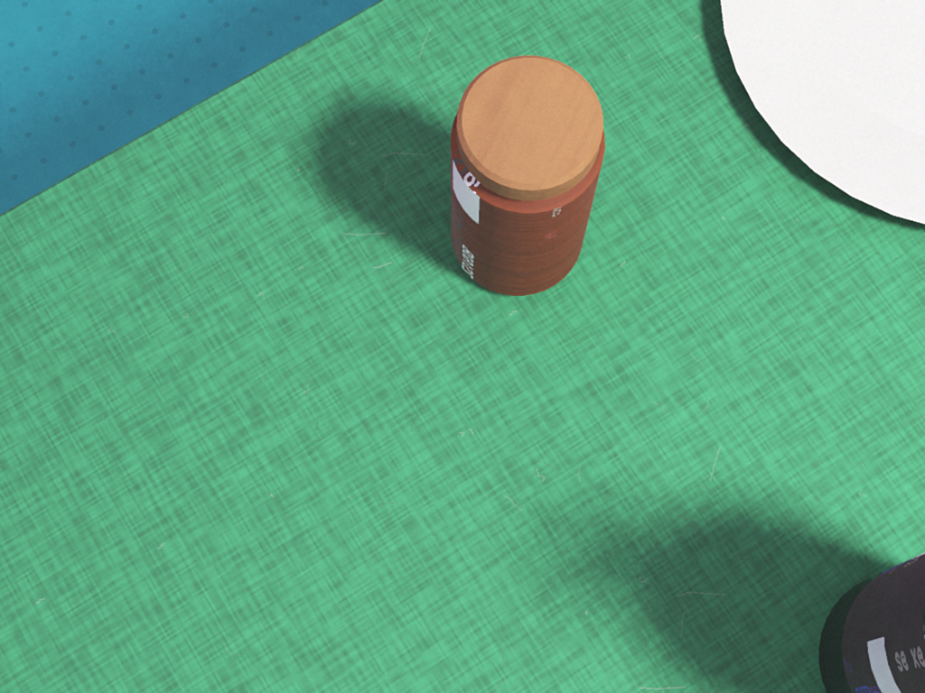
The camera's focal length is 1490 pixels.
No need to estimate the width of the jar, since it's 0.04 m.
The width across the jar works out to 0.04 m.
